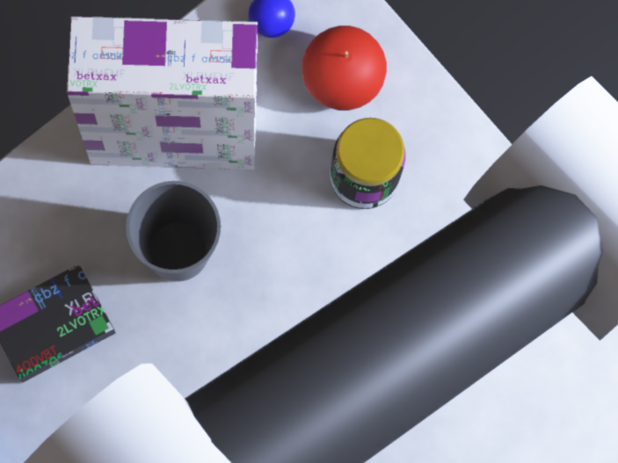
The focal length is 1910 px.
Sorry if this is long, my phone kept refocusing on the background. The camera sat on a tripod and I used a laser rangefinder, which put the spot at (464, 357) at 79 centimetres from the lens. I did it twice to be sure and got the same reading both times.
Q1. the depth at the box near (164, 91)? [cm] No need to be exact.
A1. 117 centimetres from the camera.

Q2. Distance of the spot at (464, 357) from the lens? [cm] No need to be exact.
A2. 79 centimetres.

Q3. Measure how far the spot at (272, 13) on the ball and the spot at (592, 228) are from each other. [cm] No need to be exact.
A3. Straight line: 55 centimetres.

